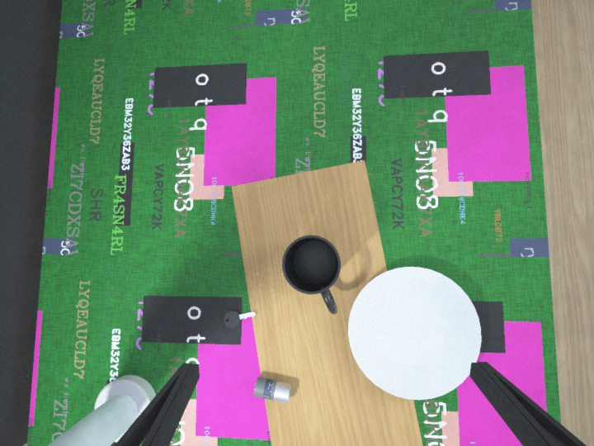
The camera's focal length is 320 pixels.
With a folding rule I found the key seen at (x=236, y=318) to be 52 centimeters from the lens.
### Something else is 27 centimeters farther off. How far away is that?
79 centimeters

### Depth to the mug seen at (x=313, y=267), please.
Around 52 centimeters

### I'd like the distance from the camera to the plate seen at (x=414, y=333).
Around 49 centimeters

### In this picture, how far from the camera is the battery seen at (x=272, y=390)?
Around 48 centimeters

